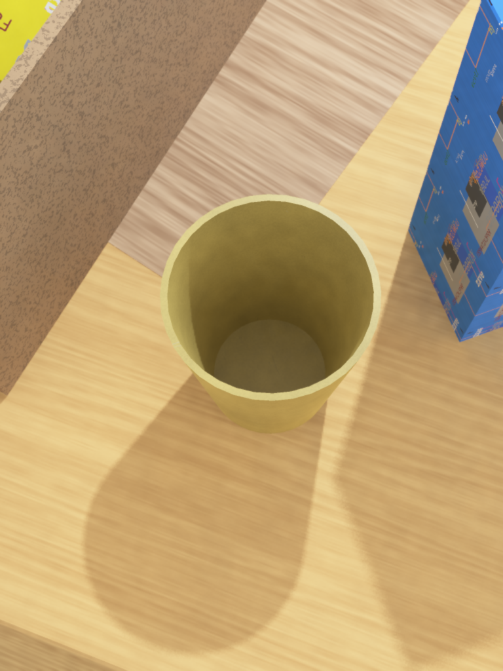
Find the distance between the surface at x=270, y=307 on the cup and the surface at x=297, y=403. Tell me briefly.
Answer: Straight line: 108 millimeters.
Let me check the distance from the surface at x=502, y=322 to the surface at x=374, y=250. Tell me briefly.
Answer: Roughly 79 millimeters.
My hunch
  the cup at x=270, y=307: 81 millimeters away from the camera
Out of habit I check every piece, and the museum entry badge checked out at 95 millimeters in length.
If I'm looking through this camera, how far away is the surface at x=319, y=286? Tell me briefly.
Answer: Roughly 465 millimeters from the viewpoint.
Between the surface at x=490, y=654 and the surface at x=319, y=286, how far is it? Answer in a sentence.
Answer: That's roughly 192 millimeters.
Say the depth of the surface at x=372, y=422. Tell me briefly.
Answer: Estimated at 501 millimeters.
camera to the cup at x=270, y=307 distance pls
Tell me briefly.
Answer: Around 504 millimeters.
